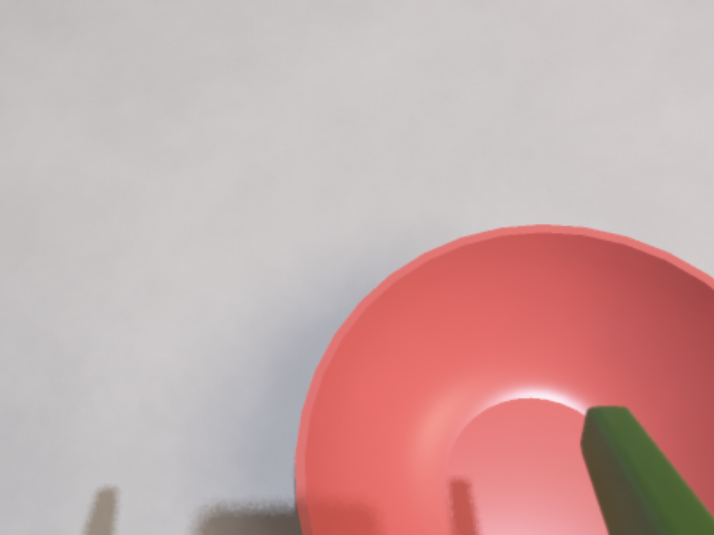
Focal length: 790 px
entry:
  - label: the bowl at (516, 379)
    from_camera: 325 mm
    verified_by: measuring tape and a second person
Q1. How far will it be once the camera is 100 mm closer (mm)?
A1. 225

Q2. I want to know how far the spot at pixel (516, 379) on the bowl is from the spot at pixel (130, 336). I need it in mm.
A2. 169

